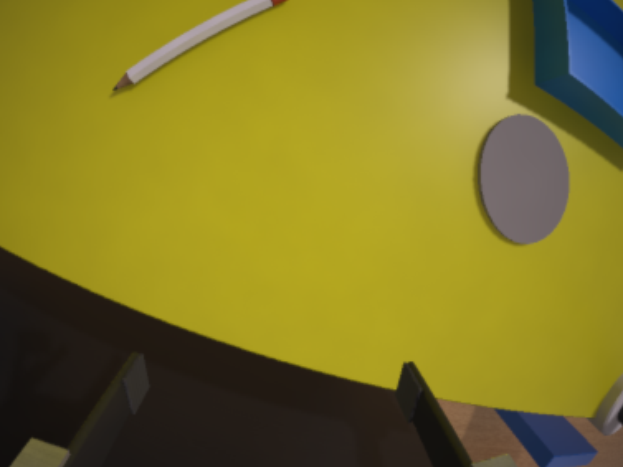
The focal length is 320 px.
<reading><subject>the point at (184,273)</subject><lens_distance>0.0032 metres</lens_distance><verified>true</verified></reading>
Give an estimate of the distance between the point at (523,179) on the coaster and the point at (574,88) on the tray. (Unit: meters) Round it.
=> 0.08 metres
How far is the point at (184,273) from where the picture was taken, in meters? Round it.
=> 0.0032 metres can't be right. It looks like about 0.18 metres.
